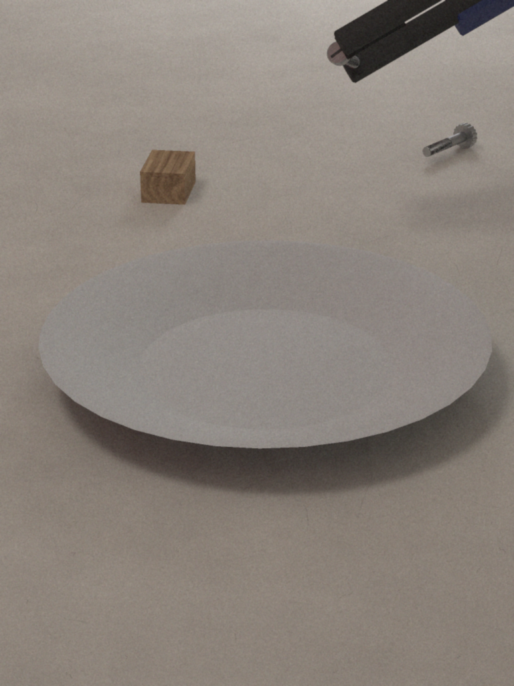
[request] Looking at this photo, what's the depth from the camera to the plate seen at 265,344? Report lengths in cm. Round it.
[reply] 70 centimeters.
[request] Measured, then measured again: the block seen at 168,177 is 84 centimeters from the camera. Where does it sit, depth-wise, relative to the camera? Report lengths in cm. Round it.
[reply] 84 centimeters.
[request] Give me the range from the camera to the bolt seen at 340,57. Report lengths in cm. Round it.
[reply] 77 centimeters.
